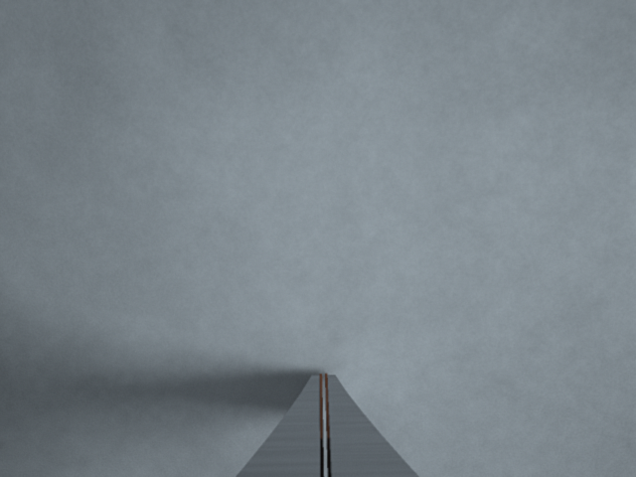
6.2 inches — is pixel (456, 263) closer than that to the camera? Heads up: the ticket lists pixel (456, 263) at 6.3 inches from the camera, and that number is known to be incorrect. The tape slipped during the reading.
Yep.

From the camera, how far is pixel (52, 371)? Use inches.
5.3

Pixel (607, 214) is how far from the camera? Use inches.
3.7

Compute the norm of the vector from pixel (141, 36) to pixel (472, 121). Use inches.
3.4

